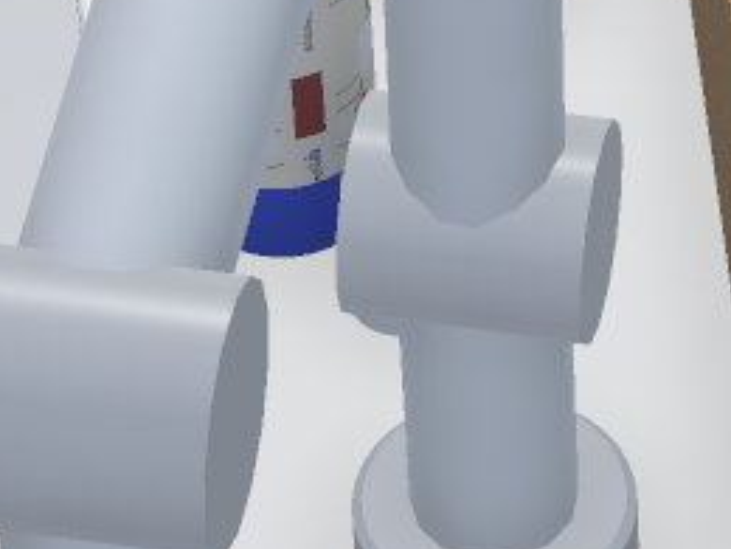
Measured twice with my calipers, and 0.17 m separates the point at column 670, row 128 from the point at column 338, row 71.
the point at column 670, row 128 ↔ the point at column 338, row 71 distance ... 0.17 m
